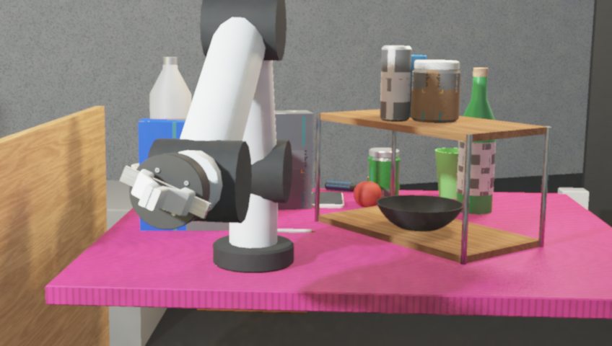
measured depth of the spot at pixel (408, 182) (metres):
5.79
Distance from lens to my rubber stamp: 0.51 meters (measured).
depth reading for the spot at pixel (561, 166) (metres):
6.26
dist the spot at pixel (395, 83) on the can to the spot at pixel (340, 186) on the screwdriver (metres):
0.53
